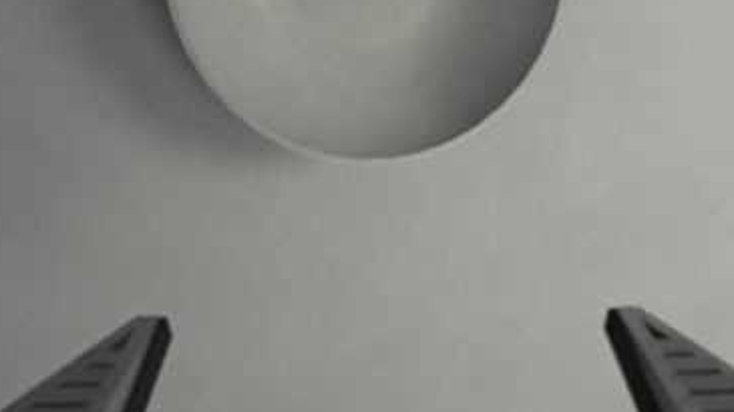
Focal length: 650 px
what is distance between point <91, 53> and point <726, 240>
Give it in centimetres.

Approx. 37.1cm

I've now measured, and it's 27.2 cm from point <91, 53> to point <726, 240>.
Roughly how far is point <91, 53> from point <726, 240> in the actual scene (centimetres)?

27.2cm

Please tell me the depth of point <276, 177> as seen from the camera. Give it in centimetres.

Approx. 25.6cm

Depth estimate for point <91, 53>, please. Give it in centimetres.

Approx. 23.5cm

